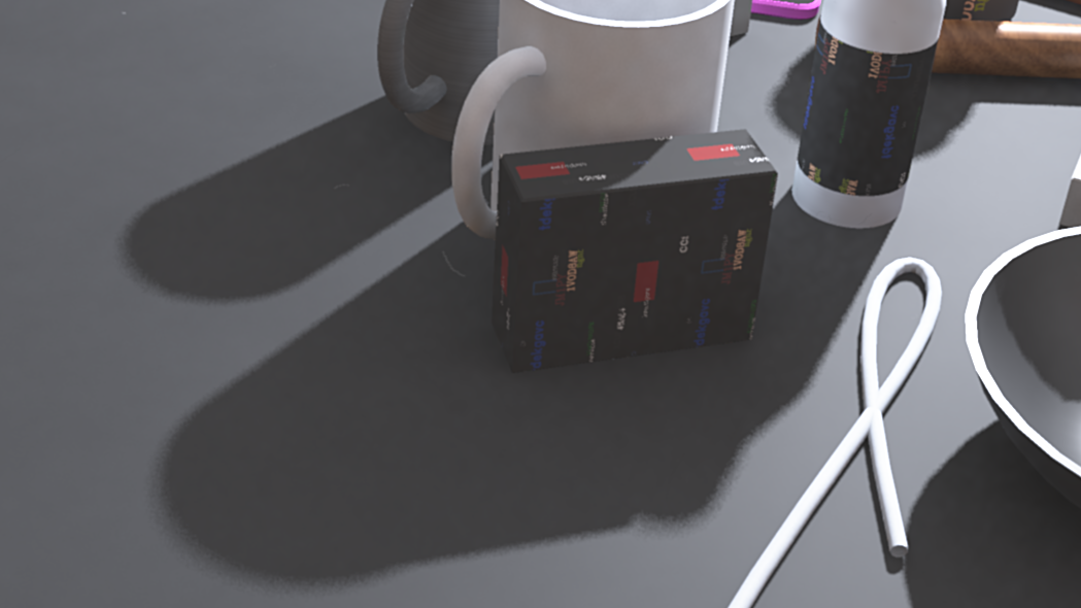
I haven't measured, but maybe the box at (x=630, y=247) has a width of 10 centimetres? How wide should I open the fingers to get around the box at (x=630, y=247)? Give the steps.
Distance ≈ 53.8 cm
Opposite edges: (495, 264), (767, 236)
Span in pixels = sqrt((767 - 495)^2 + (264 - 236)^2) = 273 px
Focal length ≈ 1600 px
True span = distance * span in pixels / focal length = 53.8 * 273 / 1600 = 9.2 cm
